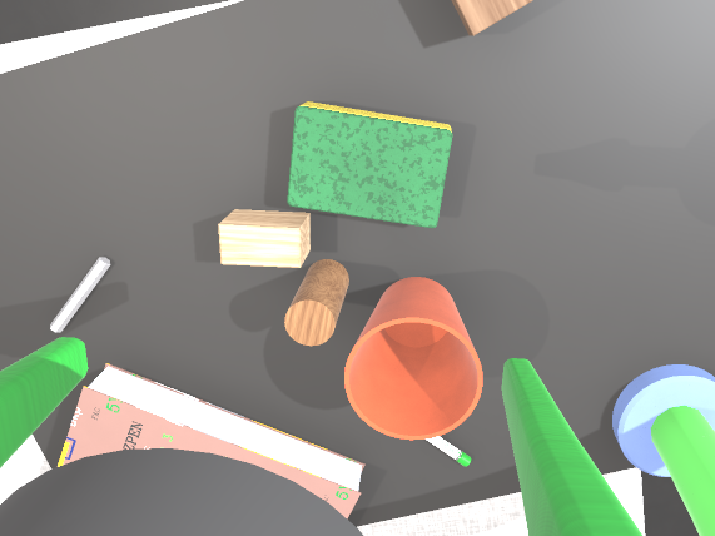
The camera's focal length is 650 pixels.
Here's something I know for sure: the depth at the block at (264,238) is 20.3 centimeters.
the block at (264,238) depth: 20.3 centimeters
